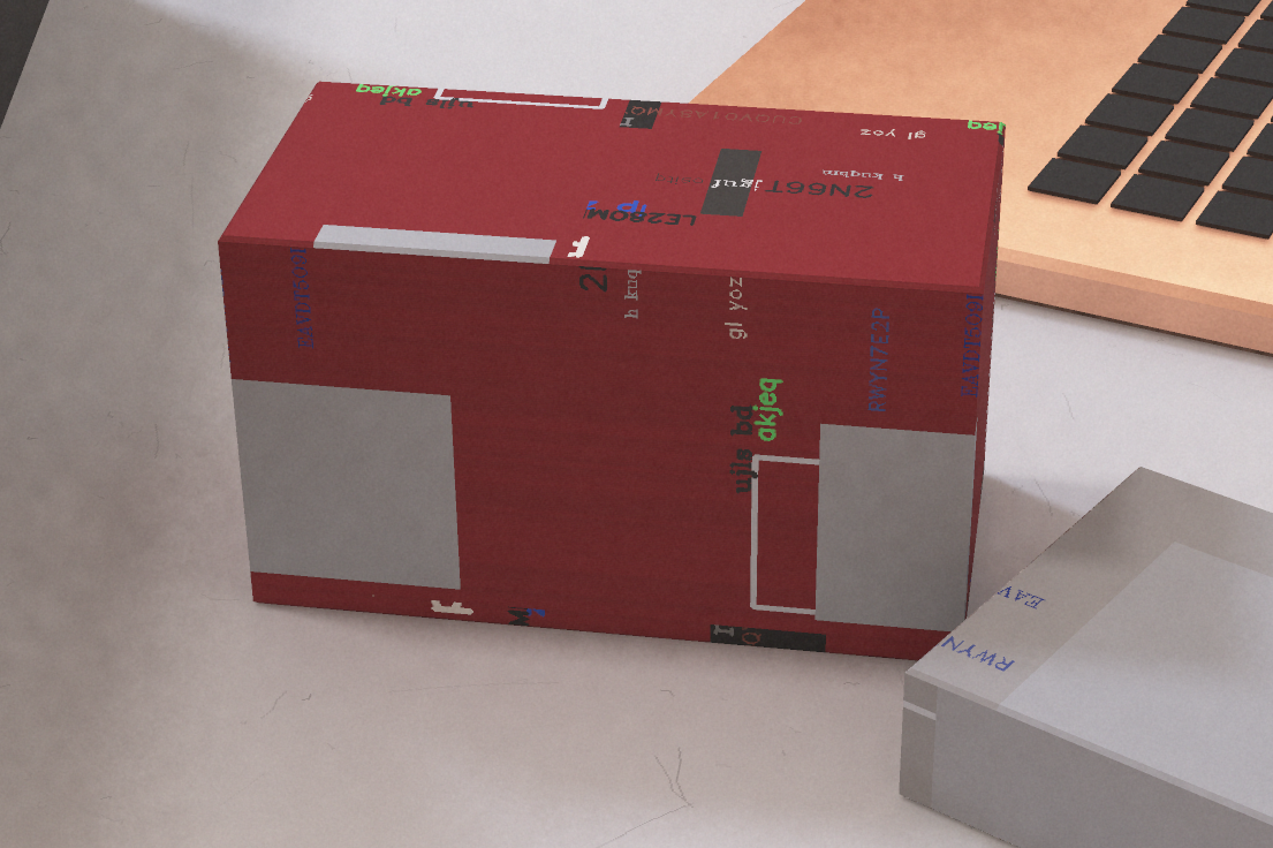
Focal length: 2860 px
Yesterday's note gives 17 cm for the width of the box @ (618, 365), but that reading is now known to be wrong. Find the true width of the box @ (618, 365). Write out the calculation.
Depth ≈ 47.8 cm
Endpoints: (229, 345), (987, 392)
Apparent span = sqrt((987 - 229)^2 + (392 - 345)^2) = 759 px
Actual span = depth * apparent span / focal length = 47.8 * 759 / 2860 = 12.7 cm
